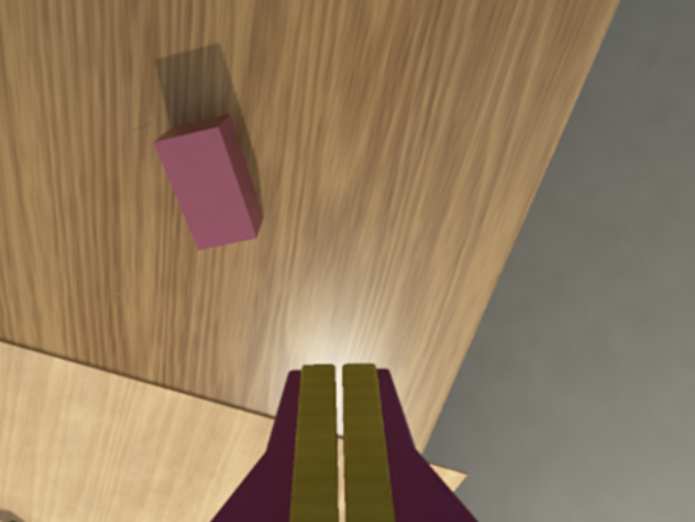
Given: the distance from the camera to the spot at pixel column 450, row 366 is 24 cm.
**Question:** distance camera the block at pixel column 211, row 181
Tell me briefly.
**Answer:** 17 cm from the camera.

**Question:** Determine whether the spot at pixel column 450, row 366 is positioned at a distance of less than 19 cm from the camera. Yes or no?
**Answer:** No.

